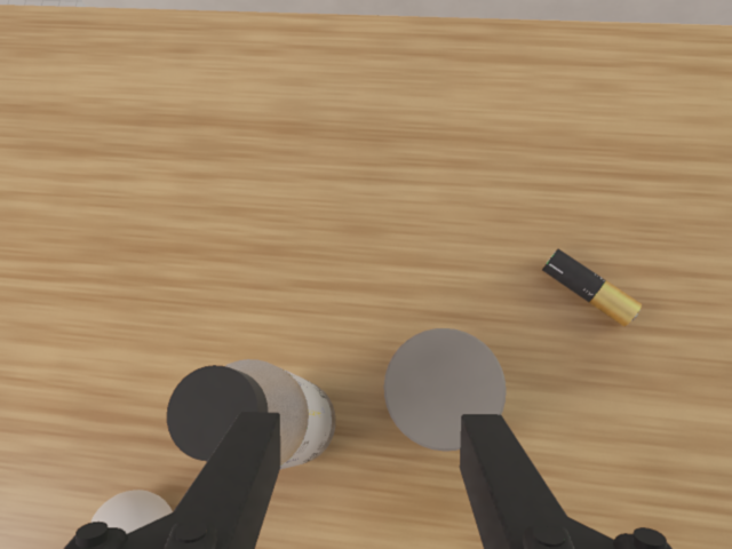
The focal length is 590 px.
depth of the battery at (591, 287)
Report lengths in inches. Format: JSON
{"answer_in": 11.7}

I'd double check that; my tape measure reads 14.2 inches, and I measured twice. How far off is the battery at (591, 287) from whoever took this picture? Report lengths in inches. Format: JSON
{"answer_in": 14.2}

